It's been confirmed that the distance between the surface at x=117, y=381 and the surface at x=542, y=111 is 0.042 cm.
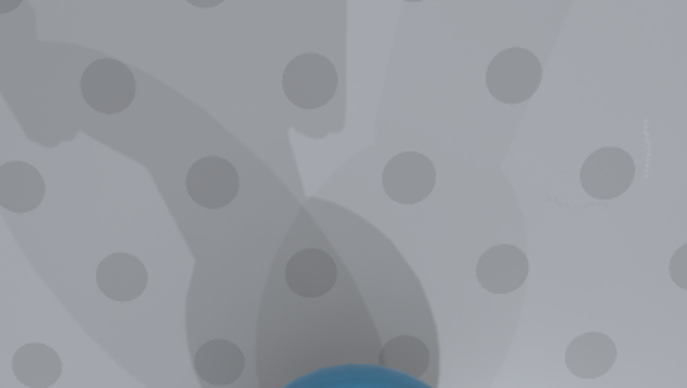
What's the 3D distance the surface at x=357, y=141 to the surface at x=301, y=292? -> 2.7 cm.
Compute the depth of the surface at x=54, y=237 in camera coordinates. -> 15.9 cm.
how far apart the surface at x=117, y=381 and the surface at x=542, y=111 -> I think there's been a mix-up: it looks like 8.4 cm, not 0.042 cm.
